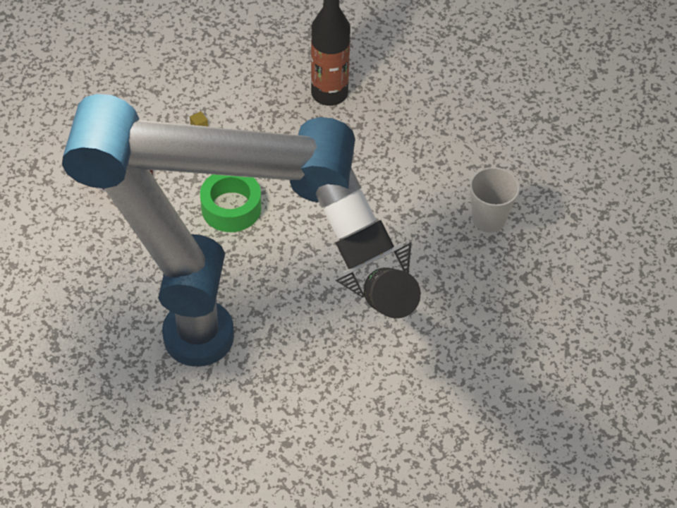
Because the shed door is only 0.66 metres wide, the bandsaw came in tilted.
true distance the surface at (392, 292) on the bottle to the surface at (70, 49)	1.1 metres
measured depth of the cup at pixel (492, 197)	2.79 metres
